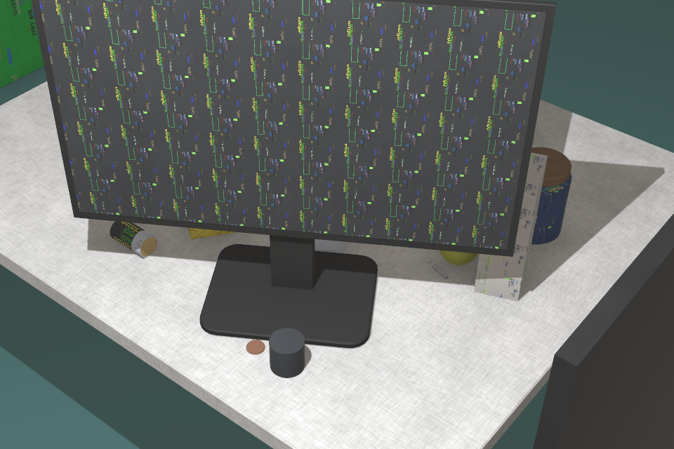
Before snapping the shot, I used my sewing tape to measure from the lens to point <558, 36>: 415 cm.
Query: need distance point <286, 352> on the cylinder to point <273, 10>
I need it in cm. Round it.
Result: The distance from point <286, 352> on the cylinder to point <273, 10> is 54 cm.
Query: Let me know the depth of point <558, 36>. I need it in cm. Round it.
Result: Relative to the camera, point <558, 36> sits at a depth of 415 cm.
